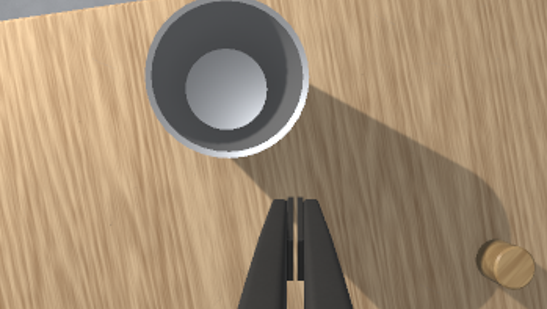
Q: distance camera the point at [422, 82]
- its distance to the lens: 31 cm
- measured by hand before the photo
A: 31 cm
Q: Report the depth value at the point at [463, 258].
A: 31.4 cm
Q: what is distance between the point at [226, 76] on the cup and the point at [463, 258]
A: 14.7 cm
